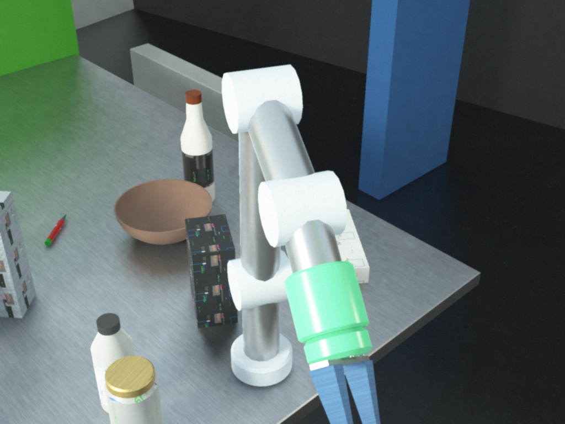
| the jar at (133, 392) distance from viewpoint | 89.1 centimetres |
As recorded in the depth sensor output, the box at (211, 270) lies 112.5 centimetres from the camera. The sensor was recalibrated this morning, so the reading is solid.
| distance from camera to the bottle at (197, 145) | 140.6 centimetres |
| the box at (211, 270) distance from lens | 112.5 centimetres |
